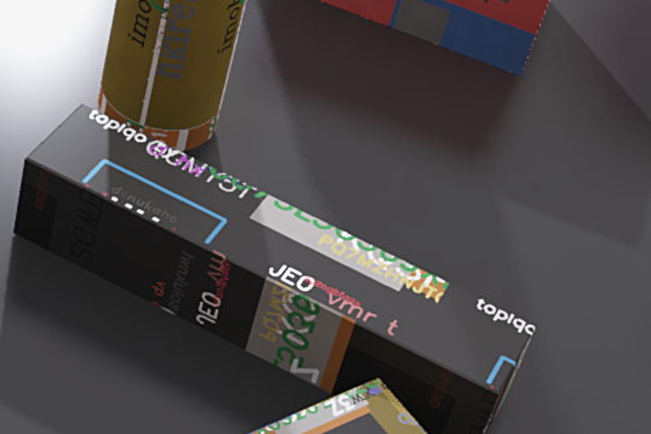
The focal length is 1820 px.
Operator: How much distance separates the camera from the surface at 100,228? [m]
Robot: Around 0.716 m.
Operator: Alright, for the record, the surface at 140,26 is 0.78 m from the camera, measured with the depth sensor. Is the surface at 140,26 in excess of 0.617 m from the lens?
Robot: Yes
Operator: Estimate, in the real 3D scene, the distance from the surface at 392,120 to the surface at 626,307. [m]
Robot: I get 0.149 m.
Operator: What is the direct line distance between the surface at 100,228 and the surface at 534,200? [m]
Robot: Straight line: 0.224 m.
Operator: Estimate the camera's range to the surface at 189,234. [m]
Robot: That's 0.73 m.
